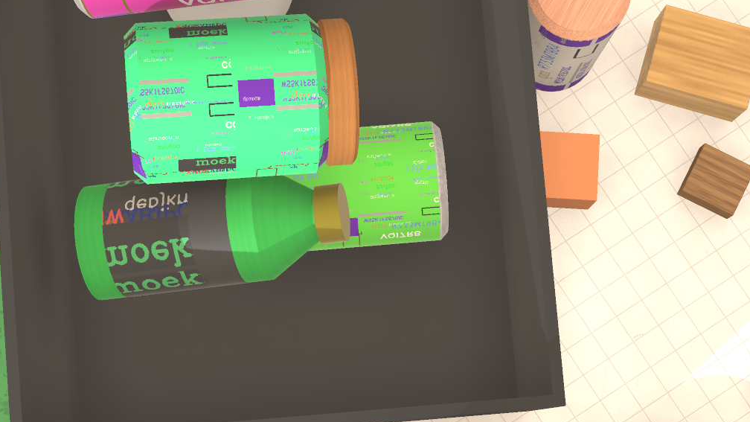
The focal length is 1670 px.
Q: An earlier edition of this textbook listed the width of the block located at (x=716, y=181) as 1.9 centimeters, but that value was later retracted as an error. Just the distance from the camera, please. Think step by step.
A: Physical size ≈ 3.3 cm
Opposite edges: (690, 168), (742, 194)
Apparent size = sqrt((742 - 690)^2 + (194 - 168)^2) = 58 px
Distance = focal length * physical size / apparent size = 1670 * 3.3 / 58 = 95.0 cm
